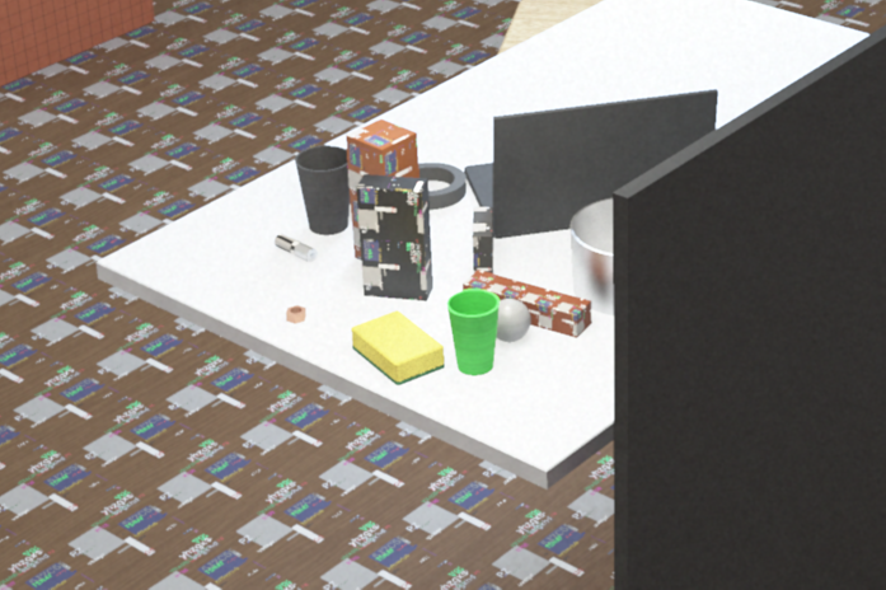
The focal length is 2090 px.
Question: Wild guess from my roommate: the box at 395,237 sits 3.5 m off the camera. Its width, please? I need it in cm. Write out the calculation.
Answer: Depth ≈ 280.1 cm
Endpoints: (360, 239), (430, 235)
Size in the image = √((430 - 360)² + (239 - 235)²) = 70 px
Real size = depth · size in the image / focal length = 280.1 · 70 / 2090 = 9.4 cm
